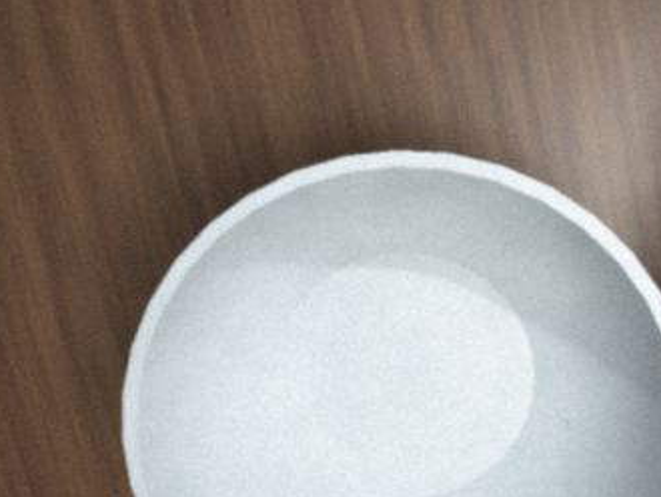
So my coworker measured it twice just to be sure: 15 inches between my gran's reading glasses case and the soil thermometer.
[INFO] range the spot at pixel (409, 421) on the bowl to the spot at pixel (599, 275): 2.5 inches.
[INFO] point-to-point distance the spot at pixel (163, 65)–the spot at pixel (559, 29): 3.7 inches.
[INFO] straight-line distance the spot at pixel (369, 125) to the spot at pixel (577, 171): 2 inches.
